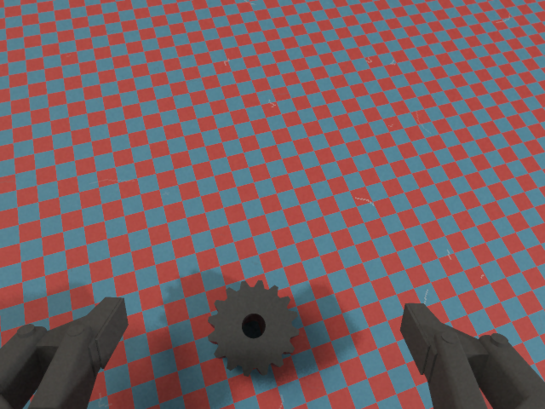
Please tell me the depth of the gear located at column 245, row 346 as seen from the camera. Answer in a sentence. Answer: The gear located at column 245, row 346 is at a depth of 12.6 cm.
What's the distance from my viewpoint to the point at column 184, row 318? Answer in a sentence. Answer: The camera sees the point at column 184, row 318 at a depth of 15.1 cm.
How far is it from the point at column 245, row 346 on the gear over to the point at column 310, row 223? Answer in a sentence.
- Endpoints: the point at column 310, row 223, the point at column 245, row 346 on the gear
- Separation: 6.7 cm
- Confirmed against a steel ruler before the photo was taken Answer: In the real scene, the point at column 245, row 346 on the gear and the point at column 310, row 223 are separated by 6.7 cm, point to point.
